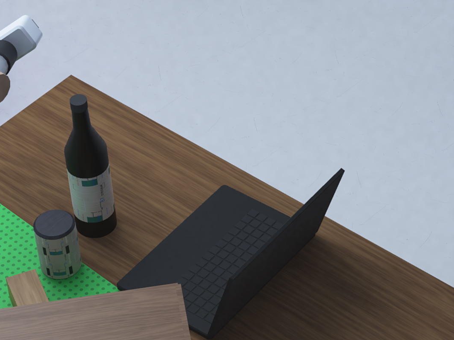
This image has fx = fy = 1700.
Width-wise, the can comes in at 0.07 m.
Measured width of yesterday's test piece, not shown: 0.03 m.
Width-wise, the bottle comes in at 0.07 m.
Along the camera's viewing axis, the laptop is 3.04 m out.
